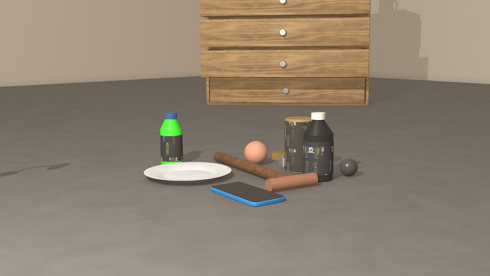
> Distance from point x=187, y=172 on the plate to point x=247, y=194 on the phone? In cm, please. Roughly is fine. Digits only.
26
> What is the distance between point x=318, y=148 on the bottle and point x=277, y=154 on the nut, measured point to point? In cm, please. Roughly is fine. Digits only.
26
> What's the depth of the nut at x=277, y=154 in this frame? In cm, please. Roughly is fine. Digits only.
150
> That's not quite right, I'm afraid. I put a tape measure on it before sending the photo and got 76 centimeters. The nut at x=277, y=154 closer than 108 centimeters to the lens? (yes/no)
Yes
